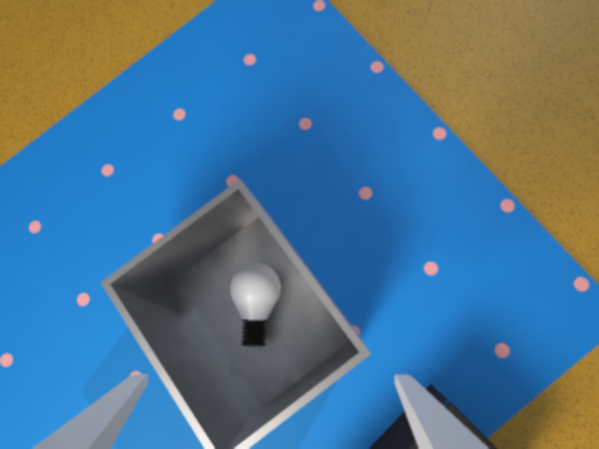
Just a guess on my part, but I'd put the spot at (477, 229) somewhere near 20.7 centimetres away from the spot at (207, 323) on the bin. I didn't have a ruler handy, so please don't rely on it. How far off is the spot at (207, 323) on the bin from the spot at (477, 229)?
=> about 16.6 centimetres
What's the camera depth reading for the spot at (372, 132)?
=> about 26.3 centimetres
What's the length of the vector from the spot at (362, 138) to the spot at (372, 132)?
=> about 0.7 centimetres
